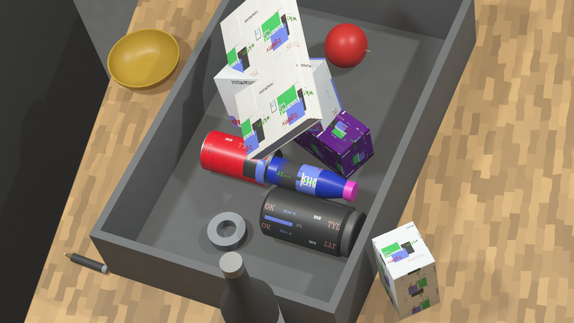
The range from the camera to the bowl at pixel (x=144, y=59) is 2.15 m.
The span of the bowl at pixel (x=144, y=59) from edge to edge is 0.12 m.
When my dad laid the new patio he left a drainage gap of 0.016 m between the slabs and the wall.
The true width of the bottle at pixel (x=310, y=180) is 0.04 m.
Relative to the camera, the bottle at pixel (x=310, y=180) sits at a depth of 1.85 m.
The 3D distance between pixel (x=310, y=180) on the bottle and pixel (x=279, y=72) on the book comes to 0.17 m.
